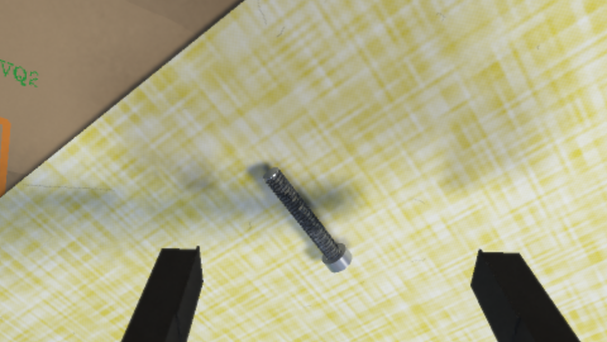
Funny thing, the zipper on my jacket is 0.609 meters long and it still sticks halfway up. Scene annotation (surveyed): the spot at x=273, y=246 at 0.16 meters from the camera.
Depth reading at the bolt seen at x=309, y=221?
0.147 meters from the camera.
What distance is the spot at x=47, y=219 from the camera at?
The depth is 0.153 meters.
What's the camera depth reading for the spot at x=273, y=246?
0.16 meters, going by the figure you gave.
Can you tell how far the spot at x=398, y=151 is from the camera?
0.145 meters.
